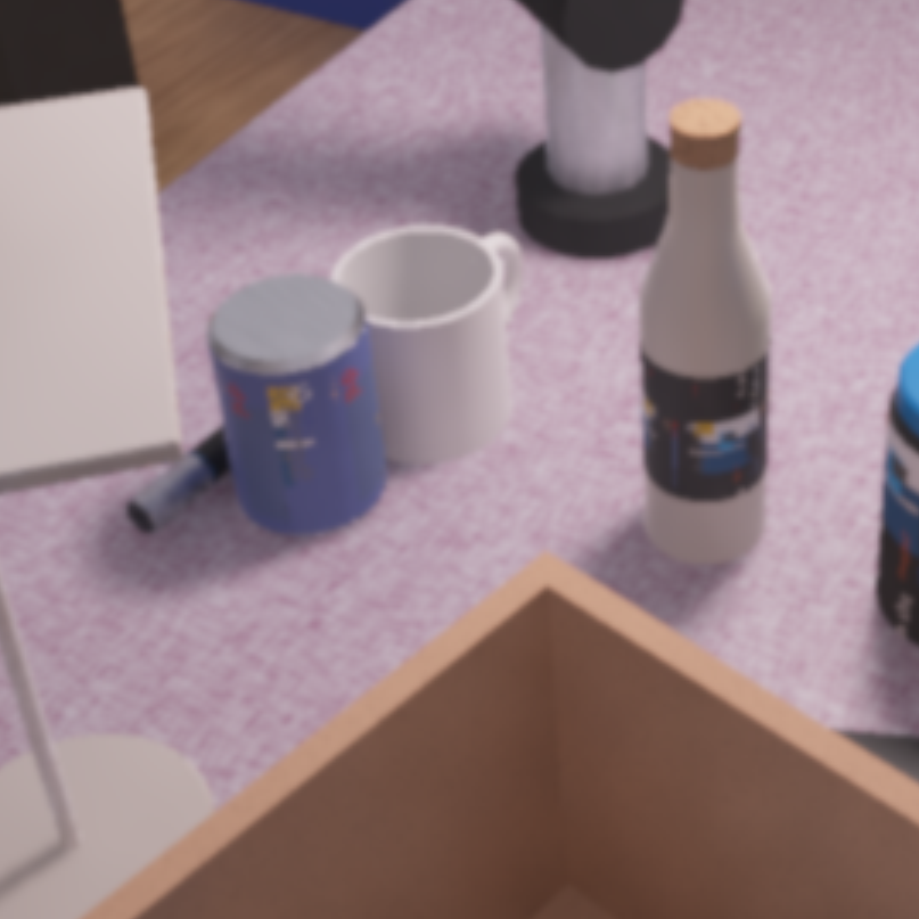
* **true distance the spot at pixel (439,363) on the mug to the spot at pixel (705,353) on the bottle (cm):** 16
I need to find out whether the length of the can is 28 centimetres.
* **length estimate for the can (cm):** 12
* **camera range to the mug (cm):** 91
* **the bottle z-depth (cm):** 81
